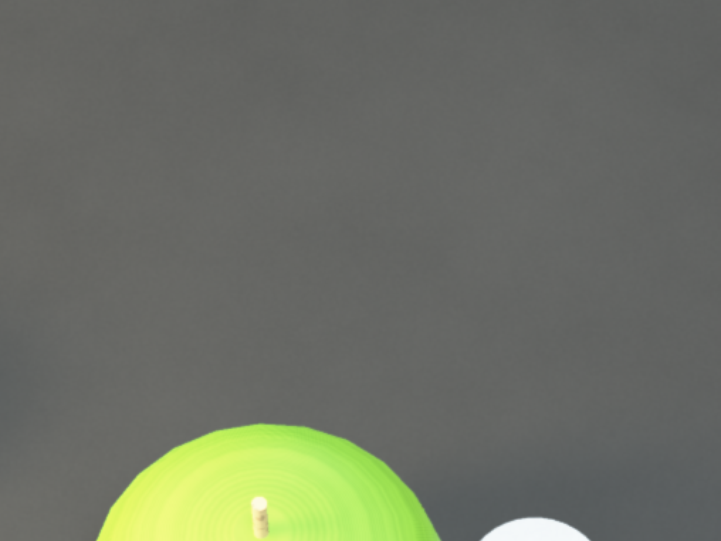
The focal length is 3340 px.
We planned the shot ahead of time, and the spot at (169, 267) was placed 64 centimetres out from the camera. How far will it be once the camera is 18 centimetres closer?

46 centimetres

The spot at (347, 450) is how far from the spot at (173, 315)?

8.1 centimetres

